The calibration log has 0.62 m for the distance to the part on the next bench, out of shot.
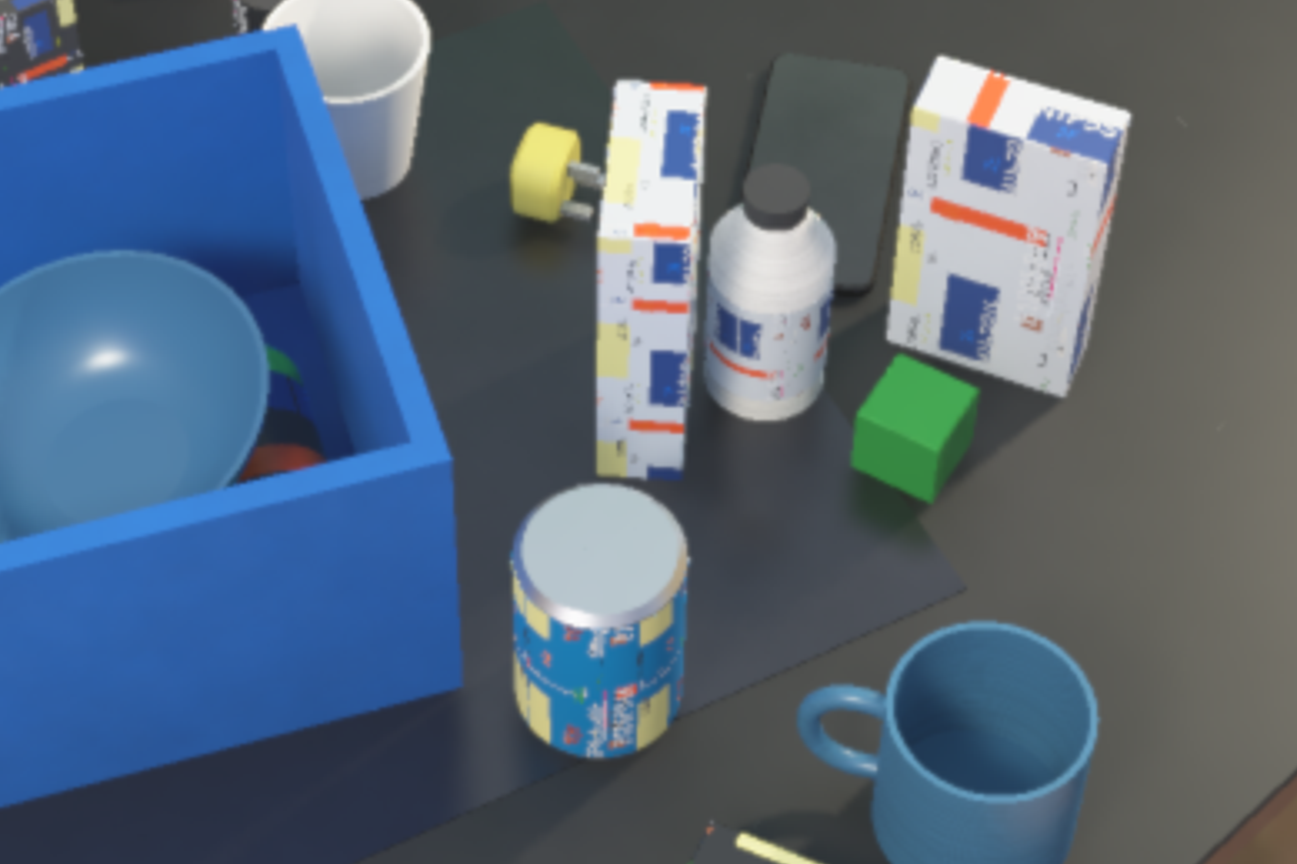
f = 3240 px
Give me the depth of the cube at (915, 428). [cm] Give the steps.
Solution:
True size ~ 5.0 cm
Opposite edges: (863, 401), (961, 451)
Apparent size = sqrt((961 - 863)**2 + (451 - 401)**2) = 110 px
Depth = focal length * true size / apparent size = 3240 * 5.0 / 110 = 147.3 cm
